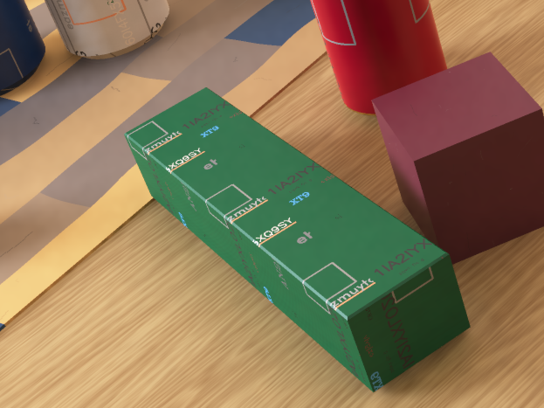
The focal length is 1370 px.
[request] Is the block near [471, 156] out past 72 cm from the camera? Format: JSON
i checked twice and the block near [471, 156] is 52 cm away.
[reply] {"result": false}
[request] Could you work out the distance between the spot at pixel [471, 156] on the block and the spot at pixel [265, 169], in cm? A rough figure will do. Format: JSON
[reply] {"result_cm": 9}
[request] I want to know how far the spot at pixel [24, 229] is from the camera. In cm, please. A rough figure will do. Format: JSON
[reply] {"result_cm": 66}
